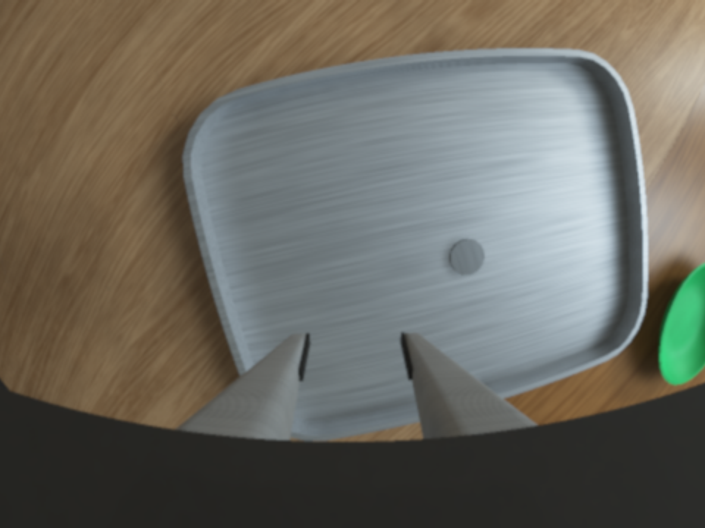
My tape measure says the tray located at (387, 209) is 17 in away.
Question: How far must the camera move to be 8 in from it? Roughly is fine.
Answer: 9 in

